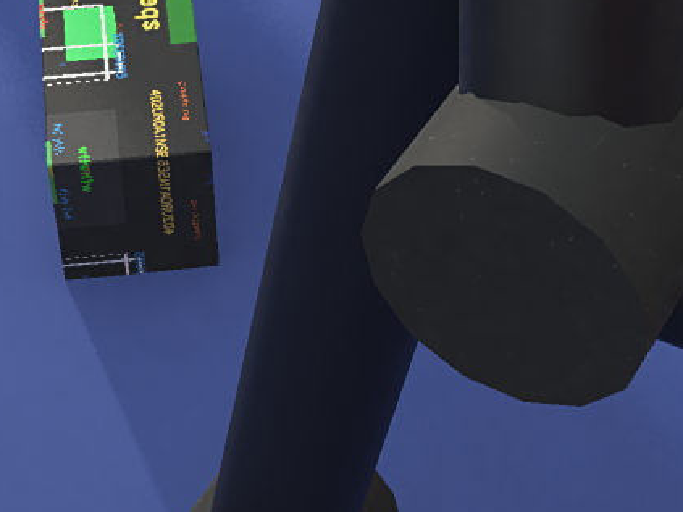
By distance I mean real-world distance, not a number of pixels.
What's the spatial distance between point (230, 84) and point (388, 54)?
around 57.2 centimetres
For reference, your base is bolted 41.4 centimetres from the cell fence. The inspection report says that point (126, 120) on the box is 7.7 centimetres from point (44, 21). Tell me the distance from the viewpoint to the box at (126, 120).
around 88.3 centimetres
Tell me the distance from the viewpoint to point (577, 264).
around 36.5 centimetres
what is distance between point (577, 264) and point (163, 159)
around 52 centimetres
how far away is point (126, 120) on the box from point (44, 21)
7.7 centimetres
